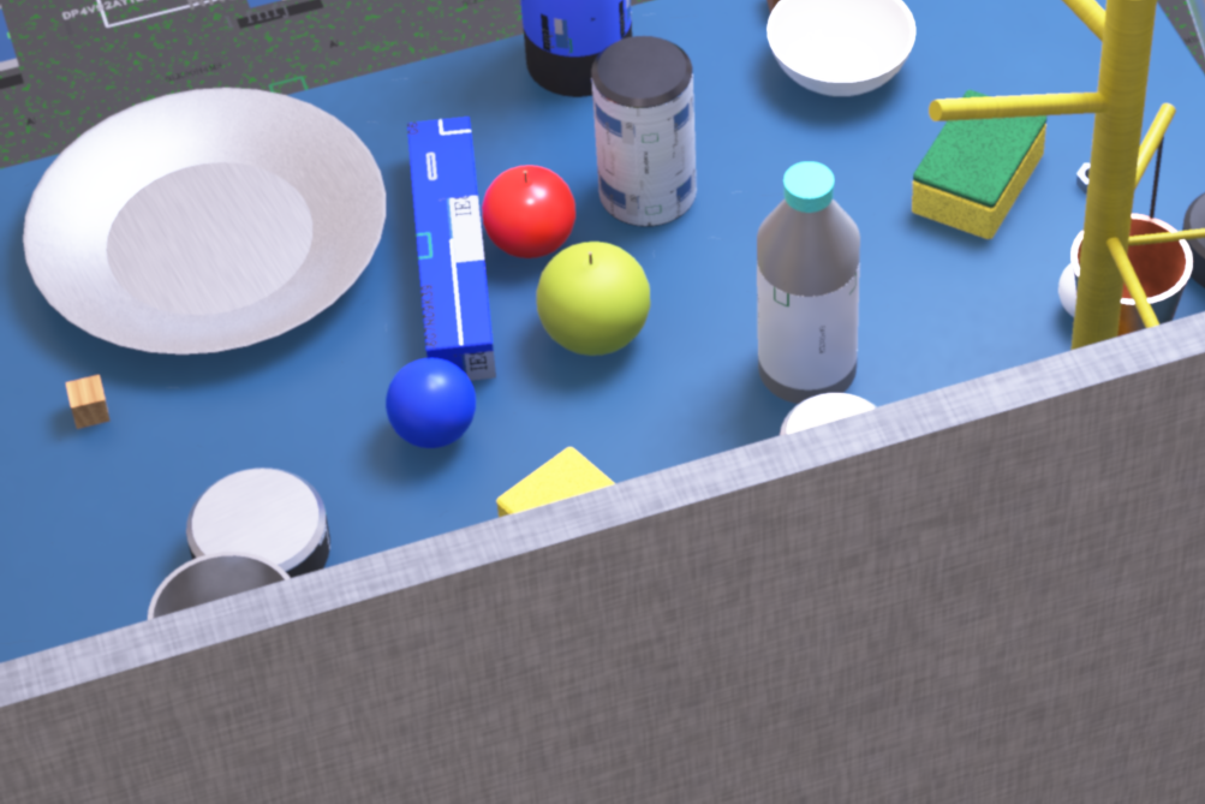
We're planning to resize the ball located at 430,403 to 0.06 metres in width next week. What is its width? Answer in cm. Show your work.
Distance ≈ 199.2 cm
Edges: (386, 403), (475, 403)
Apparent size = 475 - 386 = 89 px
Focal length ≈ 3190 px
True size = distance × apparent size / focal length = 199.2 × 89 / 3190 = 5.6 cm
